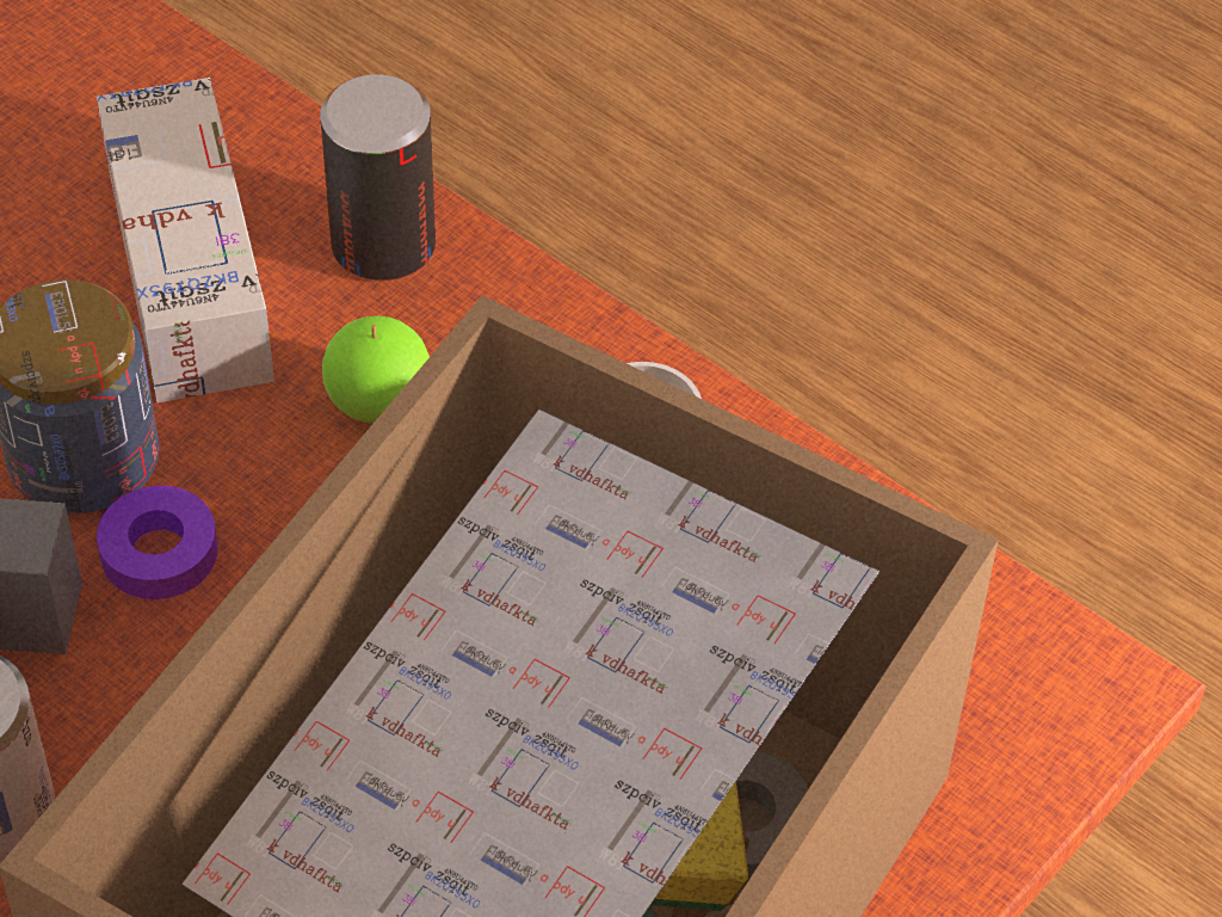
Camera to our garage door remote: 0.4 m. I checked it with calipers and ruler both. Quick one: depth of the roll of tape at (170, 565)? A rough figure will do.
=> About 1.6 m from the camera.
